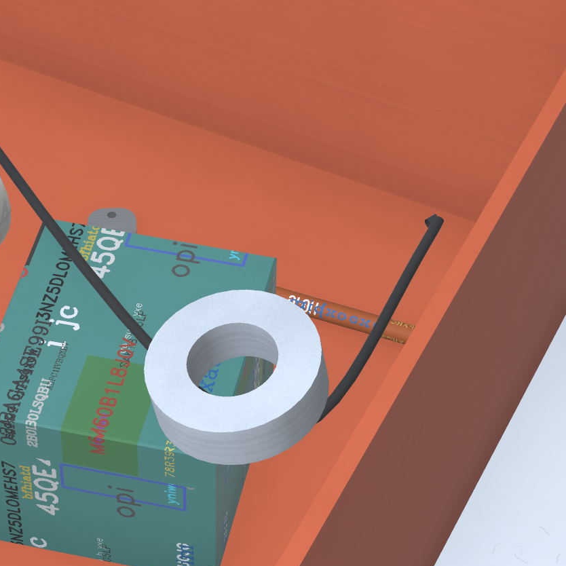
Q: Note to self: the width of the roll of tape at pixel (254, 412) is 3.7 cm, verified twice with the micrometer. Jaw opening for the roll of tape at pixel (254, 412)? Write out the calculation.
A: Real span: about 3.7 cm (as stated)
There's nothing to calculate: the width is 3.7 cm.
